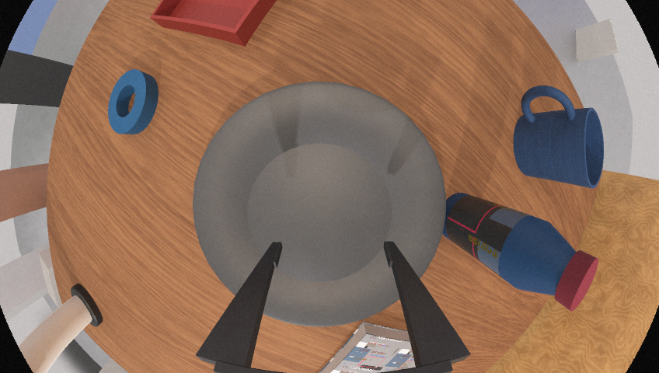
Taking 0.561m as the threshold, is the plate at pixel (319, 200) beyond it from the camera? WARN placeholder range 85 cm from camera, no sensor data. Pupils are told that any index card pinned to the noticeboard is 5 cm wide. nope
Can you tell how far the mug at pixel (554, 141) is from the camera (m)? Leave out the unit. 0.117
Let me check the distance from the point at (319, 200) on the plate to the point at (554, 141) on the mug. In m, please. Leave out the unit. 0.221
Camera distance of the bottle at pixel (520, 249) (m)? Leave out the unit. 0.084
